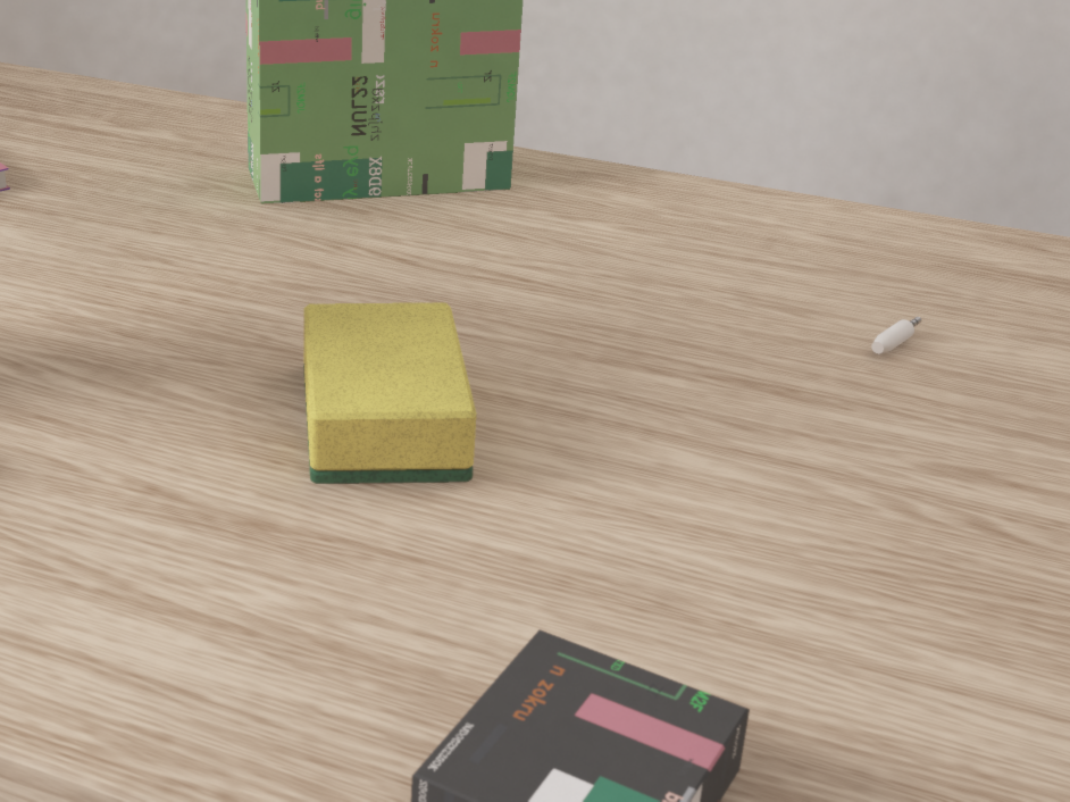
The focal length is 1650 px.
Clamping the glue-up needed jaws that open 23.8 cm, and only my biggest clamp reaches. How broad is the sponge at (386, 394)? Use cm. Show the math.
Distance ≈ 68.1 cm
Edge pixels: (306, 394), (471, 392)
Apparent span = sqrt((471 - 306)^2 + (394 - 392)^2) = 165 px
True span = distance * apparent span / focal length = 68.1 * 165 / 1650 = 6.8 cm
